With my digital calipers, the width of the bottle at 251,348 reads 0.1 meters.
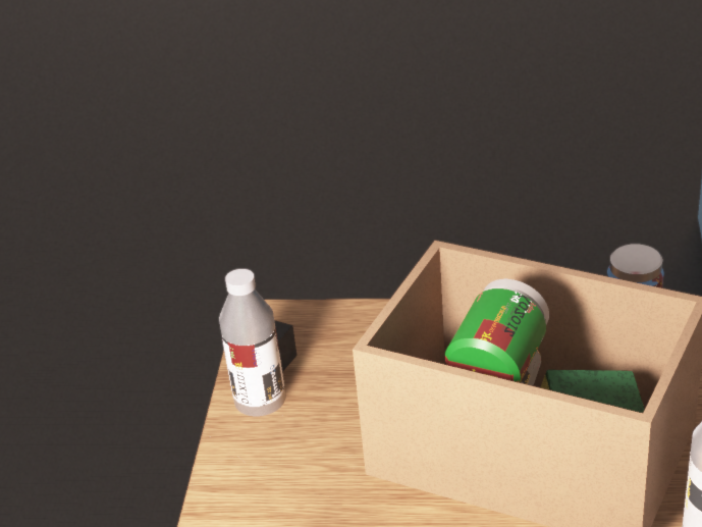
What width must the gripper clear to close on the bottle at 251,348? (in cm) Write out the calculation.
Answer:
Physical size ≈ 10.0 cm (from the question)
No estimate is needed, so the answer is 10.0 cm.
